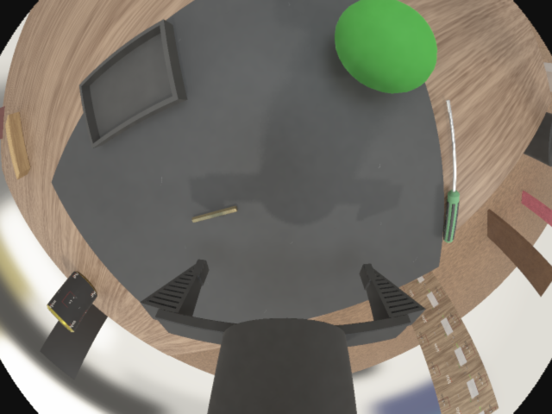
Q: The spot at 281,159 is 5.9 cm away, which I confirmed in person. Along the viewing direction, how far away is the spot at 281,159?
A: 5.9 cm
